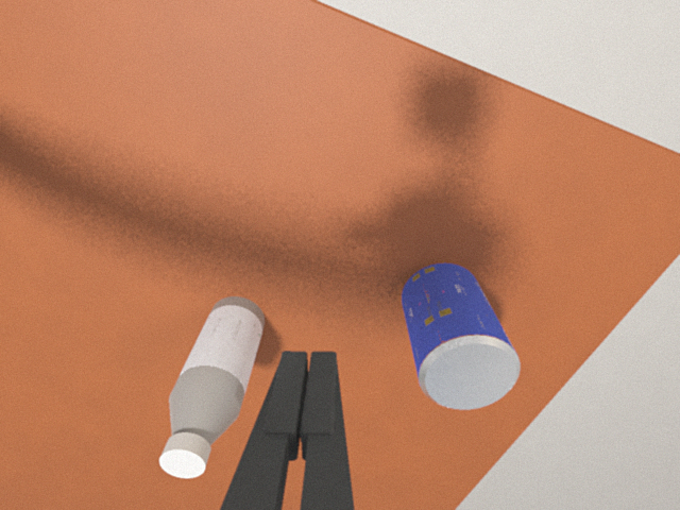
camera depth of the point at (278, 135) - 31.6 cm
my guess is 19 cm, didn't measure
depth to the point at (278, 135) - 31.6 cm
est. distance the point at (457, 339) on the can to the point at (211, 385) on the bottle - 18.2 cm
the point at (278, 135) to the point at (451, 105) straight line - 13.6 cm
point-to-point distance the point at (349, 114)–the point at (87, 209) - 24.2 cm
